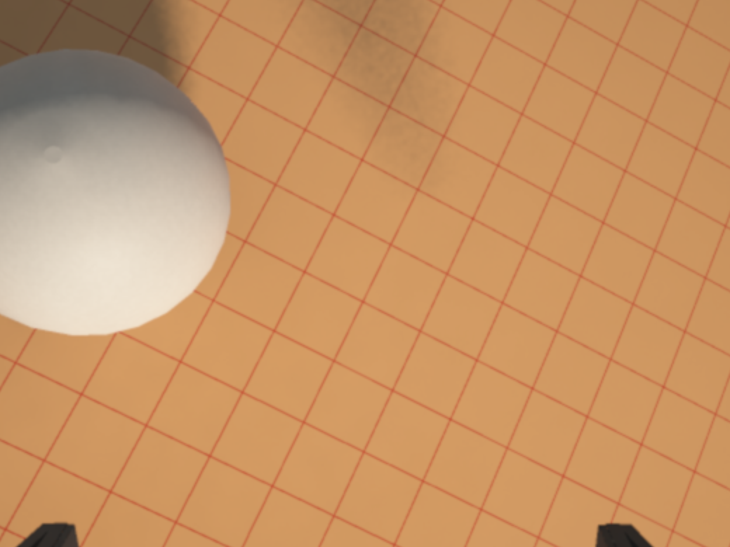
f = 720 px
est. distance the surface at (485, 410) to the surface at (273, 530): 1.8 inches
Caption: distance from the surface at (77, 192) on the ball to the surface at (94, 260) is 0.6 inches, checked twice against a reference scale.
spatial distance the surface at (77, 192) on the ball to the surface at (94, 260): 0.6 inches
